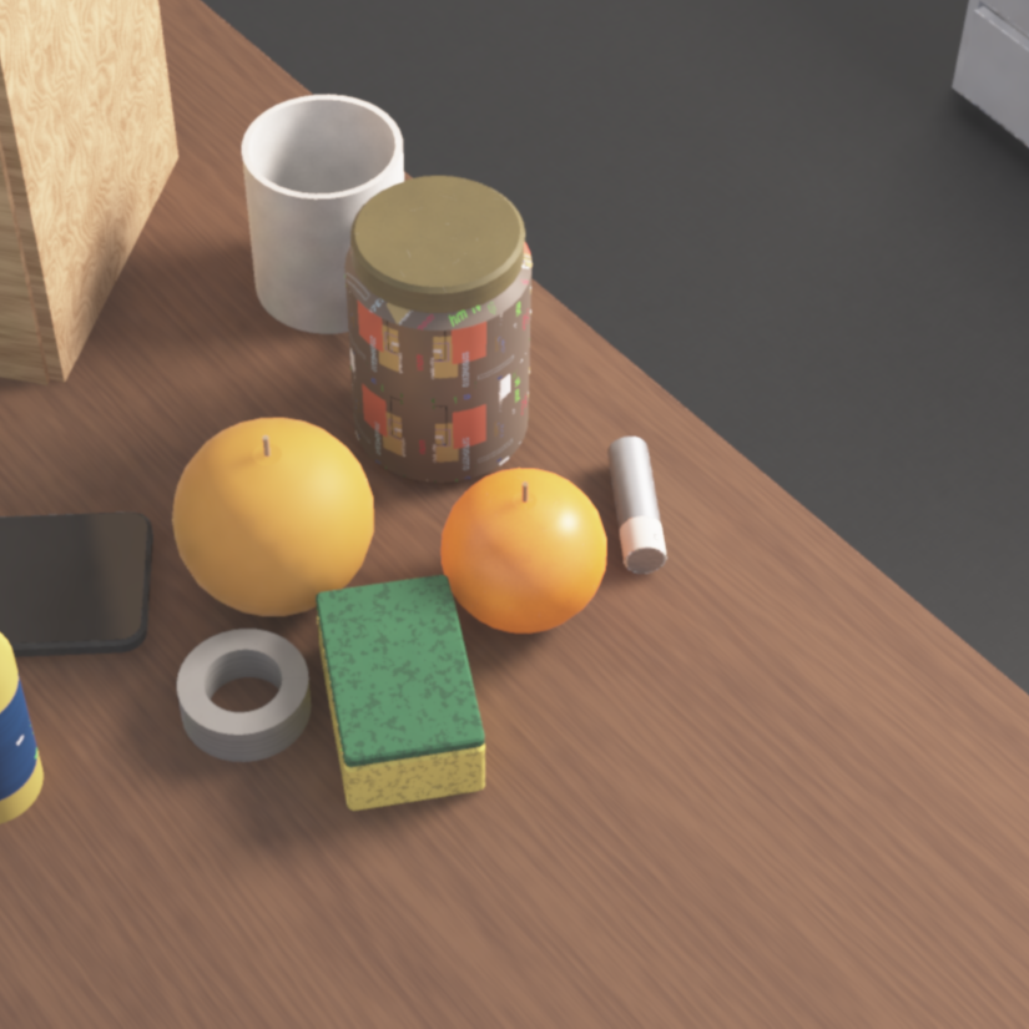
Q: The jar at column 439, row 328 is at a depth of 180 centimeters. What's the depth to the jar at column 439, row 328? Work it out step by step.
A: Distance ≈ 180.0 cm, as given
Answer: 180.0 cm
